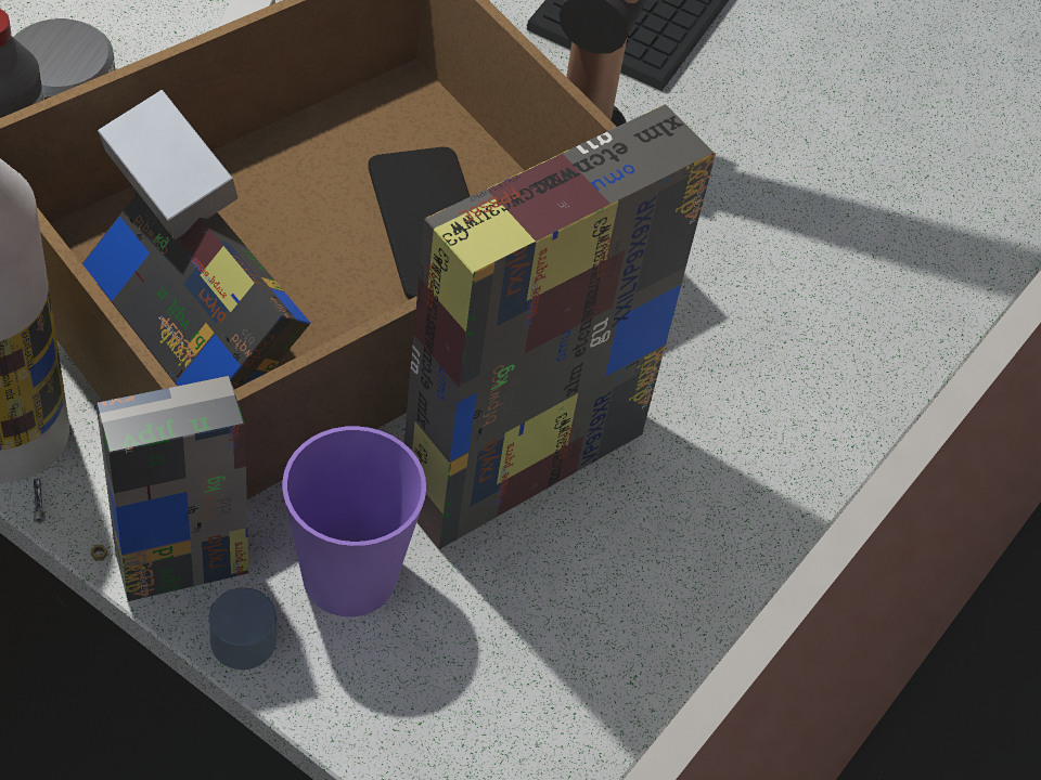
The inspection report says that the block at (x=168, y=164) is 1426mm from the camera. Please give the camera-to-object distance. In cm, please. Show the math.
Distance from the camera: about 142.6 cm (from the question)
There's nothing to calculate: the depth is 142.6 cm.
